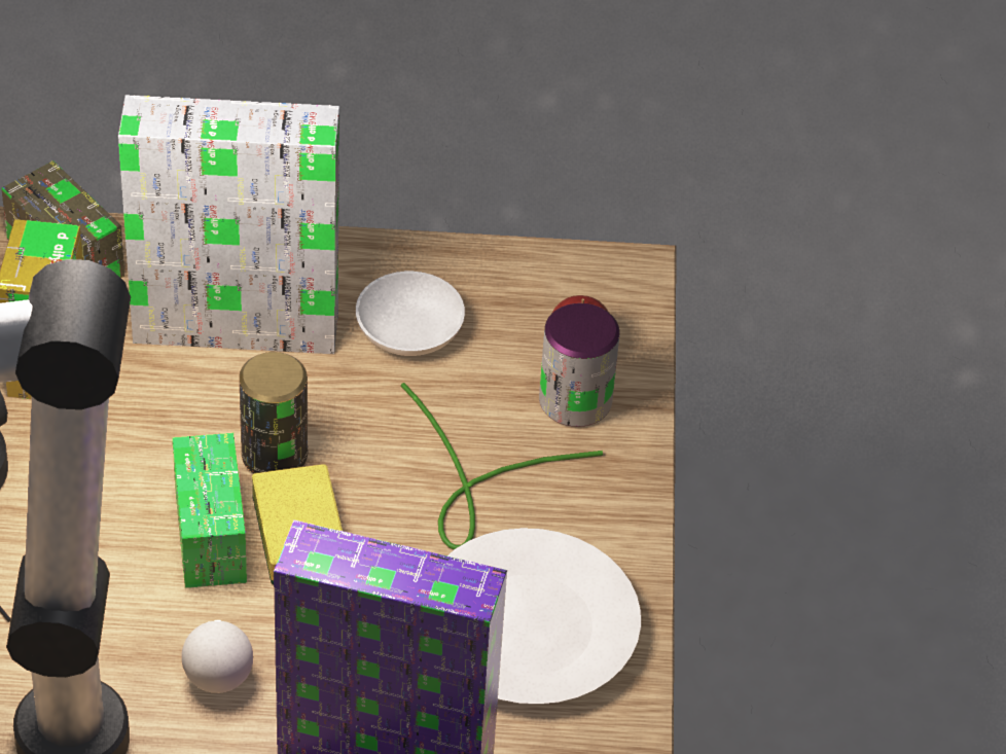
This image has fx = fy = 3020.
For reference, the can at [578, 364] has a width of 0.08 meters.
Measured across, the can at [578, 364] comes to 0.08 meters.
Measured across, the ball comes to 0.07 meters.
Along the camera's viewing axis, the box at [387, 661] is 2.9 meters out.
